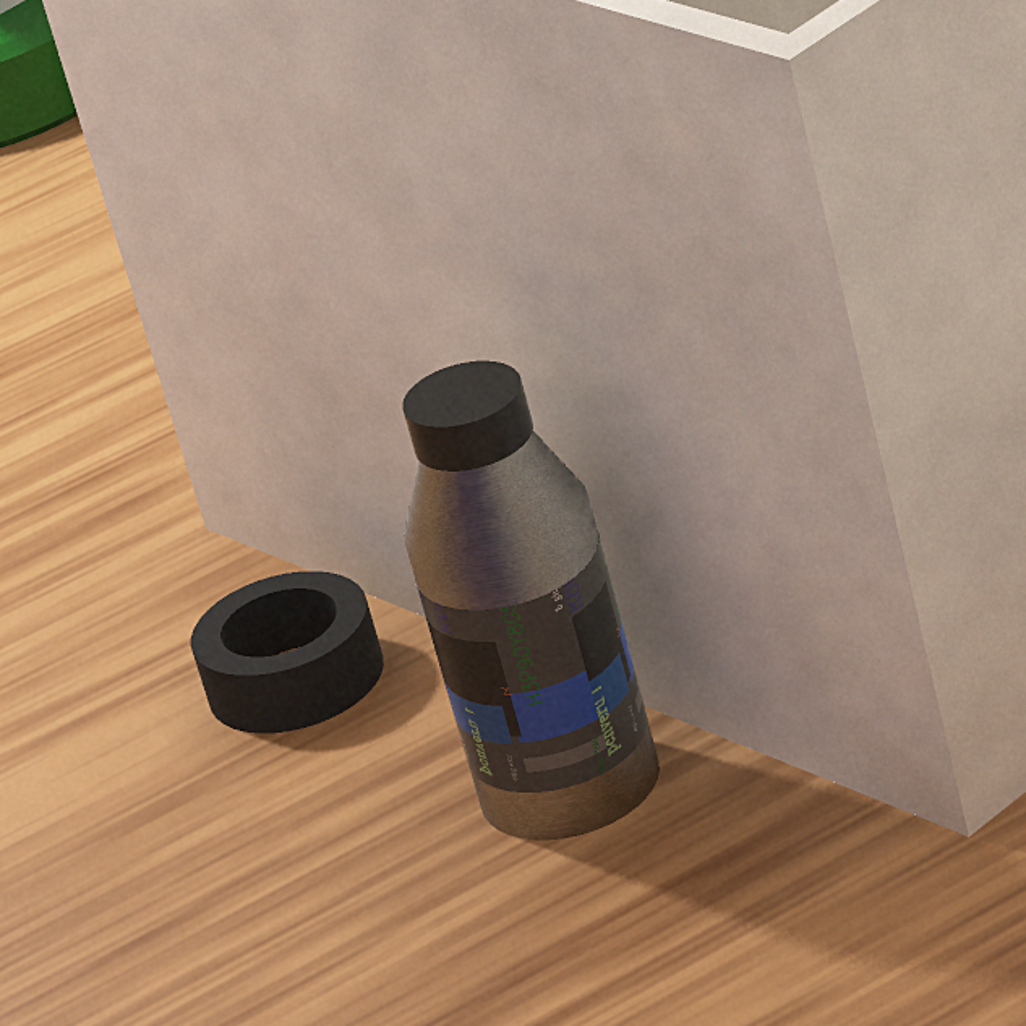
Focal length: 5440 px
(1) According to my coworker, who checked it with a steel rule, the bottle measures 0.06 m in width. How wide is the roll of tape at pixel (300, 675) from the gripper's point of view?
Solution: 0.06 m
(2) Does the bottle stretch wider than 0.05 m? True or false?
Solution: True
